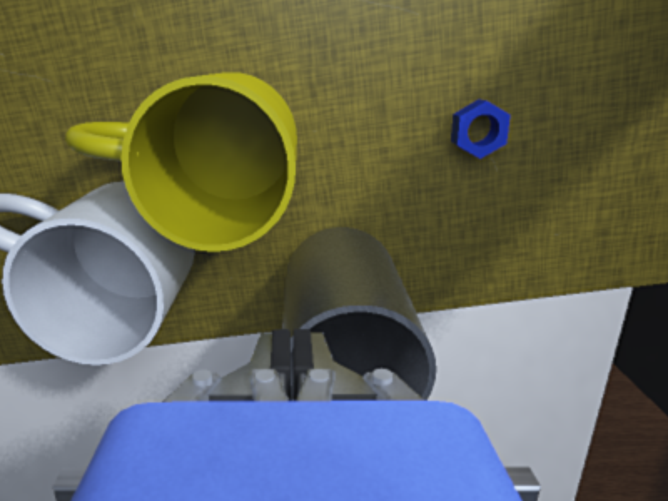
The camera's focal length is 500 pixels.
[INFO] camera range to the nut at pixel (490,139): 28.3 cm.
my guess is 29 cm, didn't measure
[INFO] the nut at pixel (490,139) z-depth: 28.3 cm.
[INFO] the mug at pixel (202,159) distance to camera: 27.9 cm.
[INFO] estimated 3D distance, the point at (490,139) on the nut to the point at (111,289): 24.2 cm.
